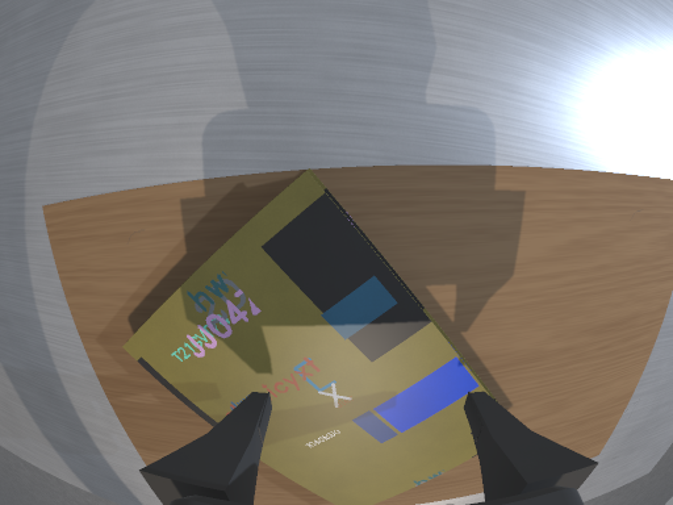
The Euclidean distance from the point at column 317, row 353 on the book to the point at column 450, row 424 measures 89 mm.
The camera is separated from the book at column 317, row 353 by 145 mm.
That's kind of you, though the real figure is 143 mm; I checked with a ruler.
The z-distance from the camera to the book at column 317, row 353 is 143 mm.
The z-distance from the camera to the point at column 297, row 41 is 115 mm.
